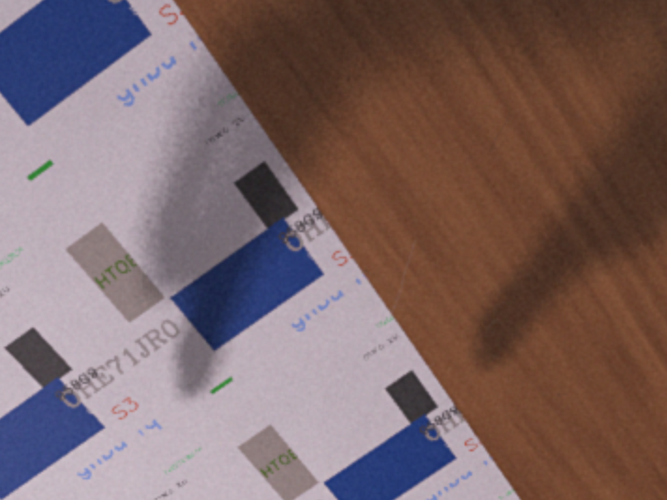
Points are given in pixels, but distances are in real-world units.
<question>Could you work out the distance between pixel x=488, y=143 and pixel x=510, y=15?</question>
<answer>about 4 cm</answer>
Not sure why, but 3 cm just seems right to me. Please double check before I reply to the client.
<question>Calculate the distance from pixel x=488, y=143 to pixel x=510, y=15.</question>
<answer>about 4 cm</answer>
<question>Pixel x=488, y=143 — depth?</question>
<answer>about 20 cm</answer>
